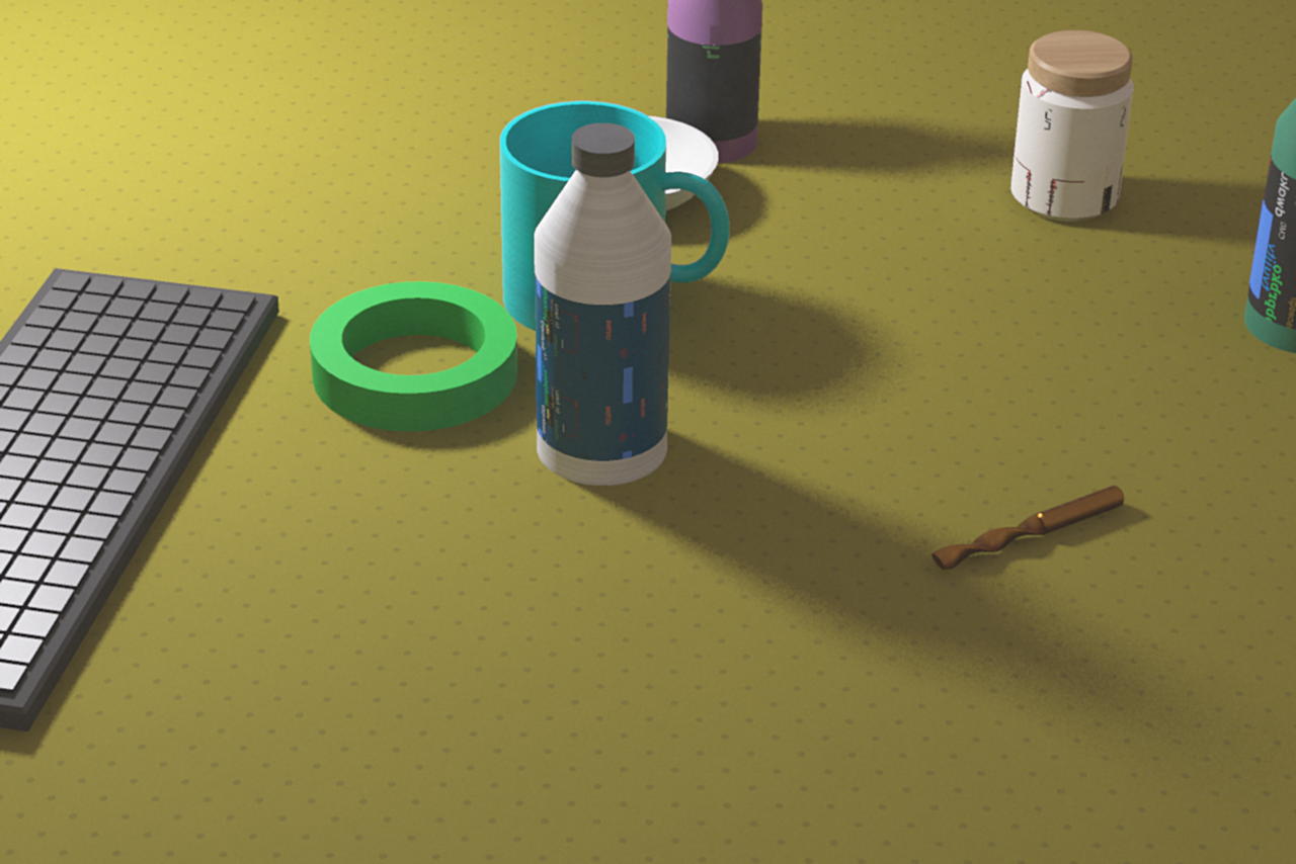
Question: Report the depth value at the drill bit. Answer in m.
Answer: 1.32 metres.

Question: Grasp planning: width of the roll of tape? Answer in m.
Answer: 0.11 metres.

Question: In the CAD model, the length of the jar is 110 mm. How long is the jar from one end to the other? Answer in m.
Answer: 0.11 metres.

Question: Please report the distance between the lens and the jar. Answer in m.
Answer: 1.53 metres.

